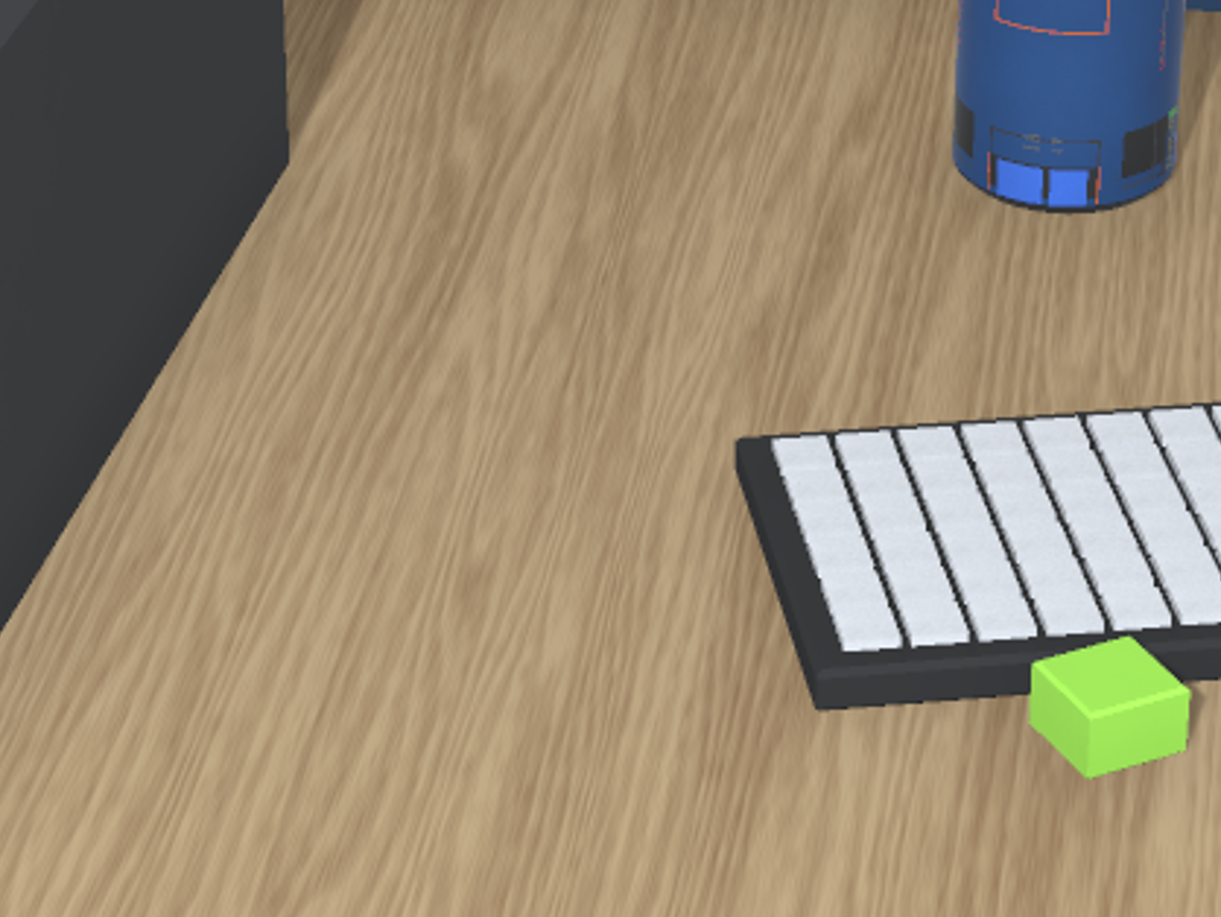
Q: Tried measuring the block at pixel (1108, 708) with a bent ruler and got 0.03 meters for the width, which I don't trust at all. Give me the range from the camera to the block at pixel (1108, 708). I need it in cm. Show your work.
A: Physical span ≈ 4.3 cm
Opposite edges: (1034, 728), (1183, 686)
Span in the image = sqrt((1183 - 1034)^2 + (728 - 686)^2) = 155 px
Focal length ≈ 4610 px
Distance = focal length * physical span / span in the image = 4610 * 4.3 / 155 = 127.9 cm
